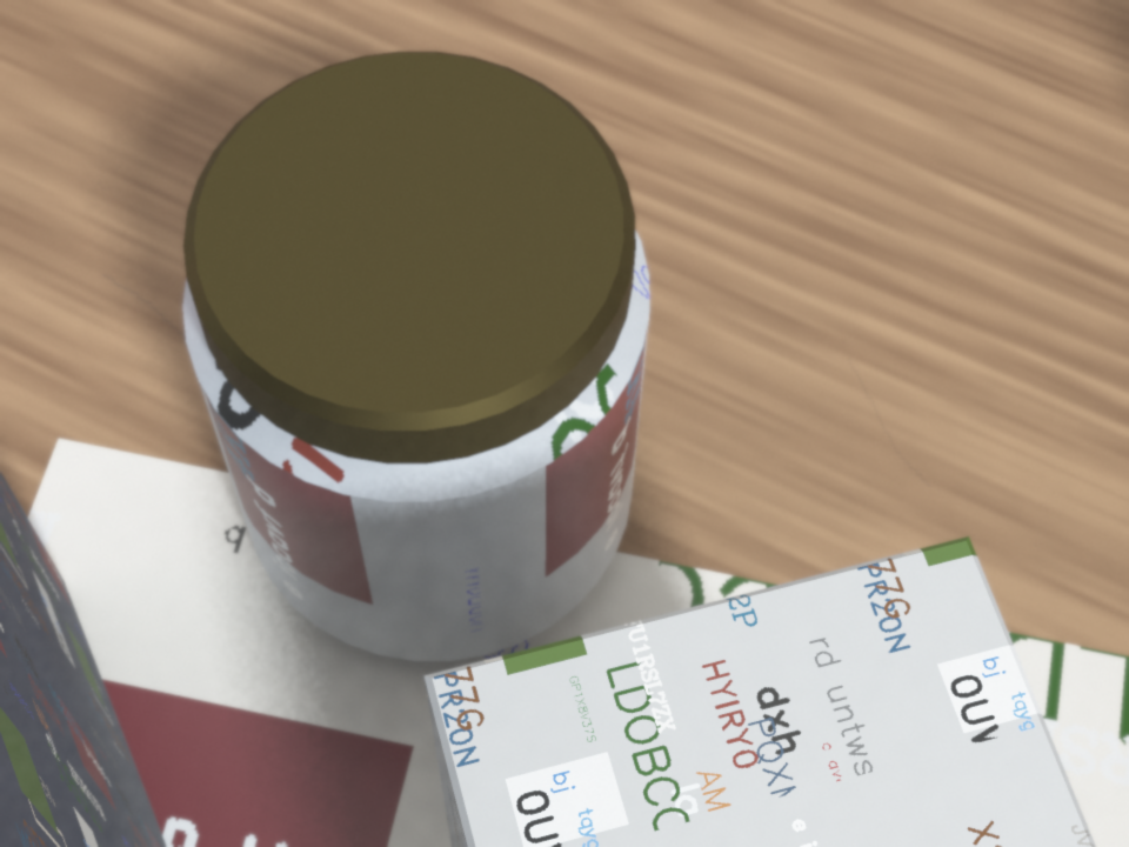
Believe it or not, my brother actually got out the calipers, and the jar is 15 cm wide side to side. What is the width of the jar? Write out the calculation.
Actual size ≈ 15.0 cm, as given
So the width is 15.0 cm.
